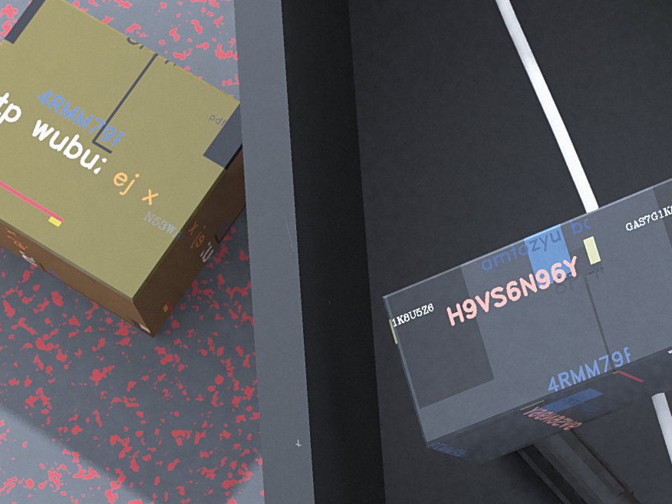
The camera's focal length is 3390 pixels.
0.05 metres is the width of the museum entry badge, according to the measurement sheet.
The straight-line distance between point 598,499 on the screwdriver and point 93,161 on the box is 0.19 metres.
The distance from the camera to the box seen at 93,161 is 1.03 metres.
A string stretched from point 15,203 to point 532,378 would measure 0.23 metres.
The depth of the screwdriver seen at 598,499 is 0.98 metres.
